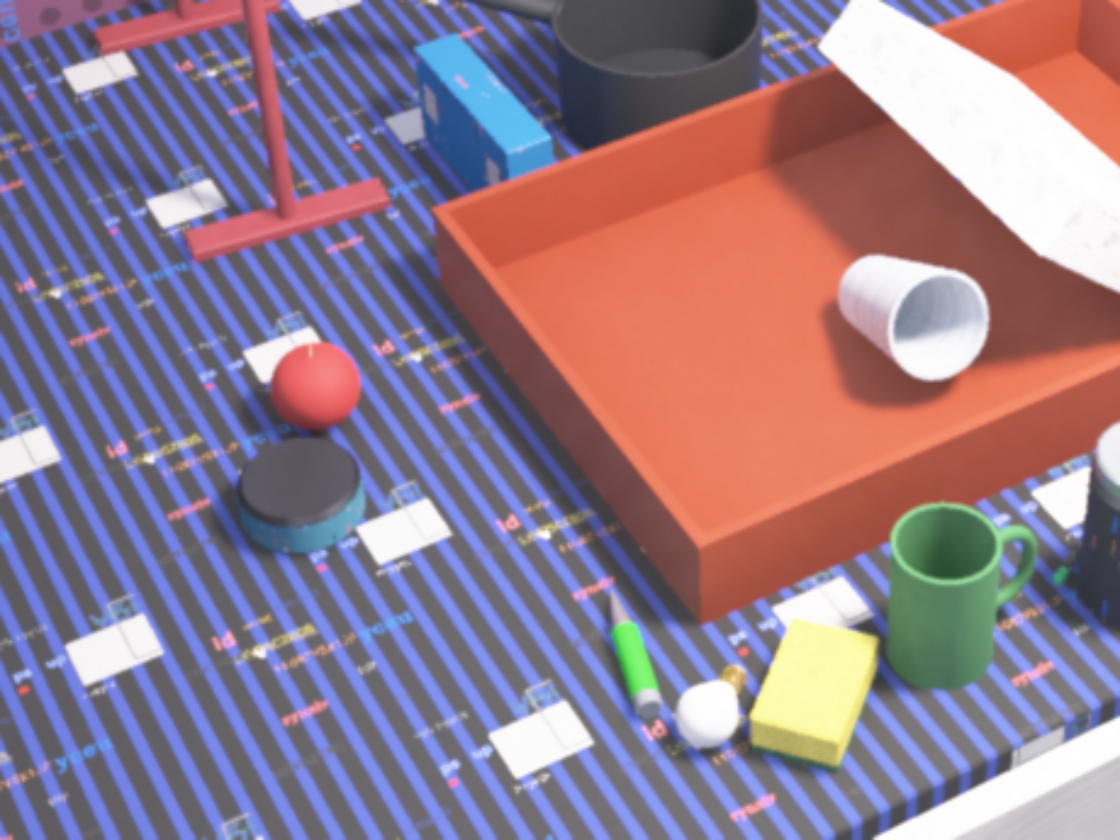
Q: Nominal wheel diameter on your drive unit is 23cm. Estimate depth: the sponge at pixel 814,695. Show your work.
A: Physical span ≈ 6.1 cm
Edges: (768, 676), (859, 711)
Span in the image = √((859 − 768)² + (711 − 676)²) = 97 px
Focal length ≈ 2490 px
Depth = focal length × physical span / span in the image = 2490 × 6.1 / 97 = 156.6 cm
